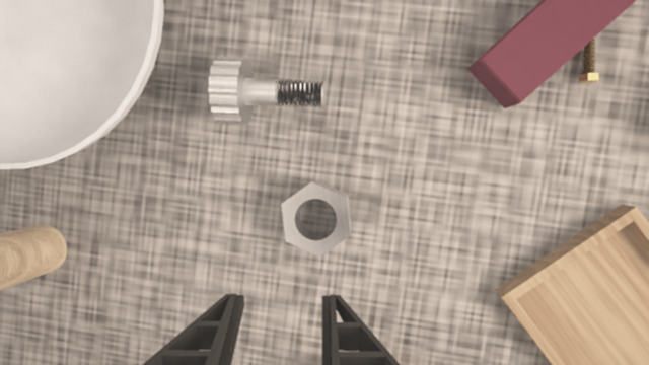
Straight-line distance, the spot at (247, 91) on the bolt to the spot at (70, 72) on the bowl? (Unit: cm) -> 12.6 centimetres.
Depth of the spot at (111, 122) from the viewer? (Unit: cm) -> 22.5 centimetres.
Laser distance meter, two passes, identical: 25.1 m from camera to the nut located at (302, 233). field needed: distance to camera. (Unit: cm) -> That 25.1 m doesn't fit this picture. I'd estimate 25.1 centimetres.
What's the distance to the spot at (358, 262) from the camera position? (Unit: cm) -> 26.5 centimetres.
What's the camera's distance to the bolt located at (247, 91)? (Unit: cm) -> 23.7 centimetres.
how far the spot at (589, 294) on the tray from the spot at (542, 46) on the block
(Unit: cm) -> 14.8 centimetres.
